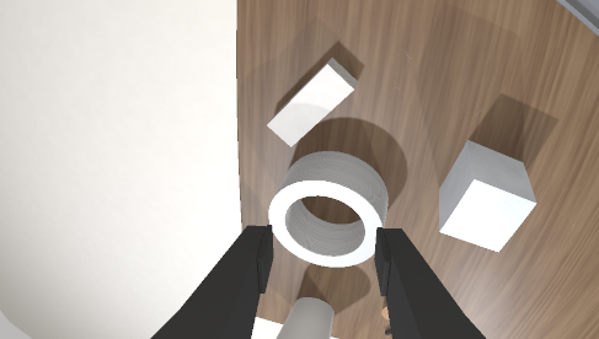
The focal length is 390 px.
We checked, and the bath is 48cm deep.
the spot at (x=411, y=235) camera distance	39.7cm
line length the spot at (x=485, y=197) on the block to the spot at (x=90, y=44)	129.3cm
